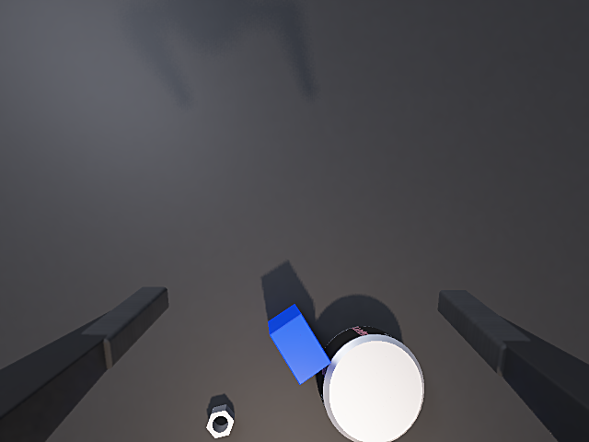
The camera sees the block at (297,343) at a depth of 22.1 centimeters.
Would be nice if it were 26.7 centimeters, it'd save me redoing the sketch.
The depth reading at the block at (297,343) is 22.1 centimeters.
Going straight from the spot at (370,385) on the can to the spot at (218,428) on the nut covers 13.1 centimeters.
